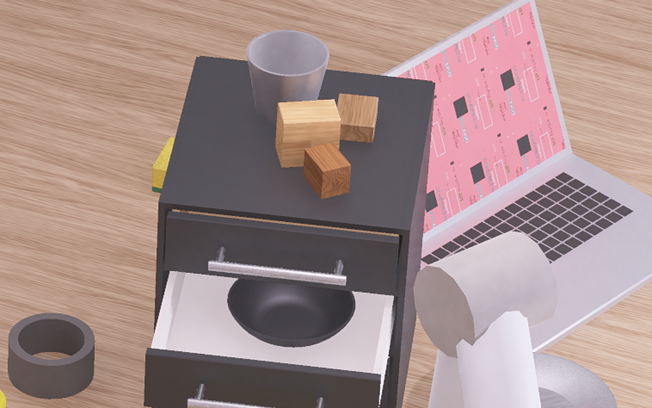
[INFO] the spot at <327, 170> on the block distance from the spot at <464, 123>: 58 cm
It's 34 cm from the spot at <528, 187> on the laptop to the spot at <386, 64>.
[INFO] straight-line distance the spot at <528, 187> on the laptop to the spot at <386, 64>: 34 cm
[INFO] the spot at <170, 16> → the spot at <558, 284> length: 77 cm
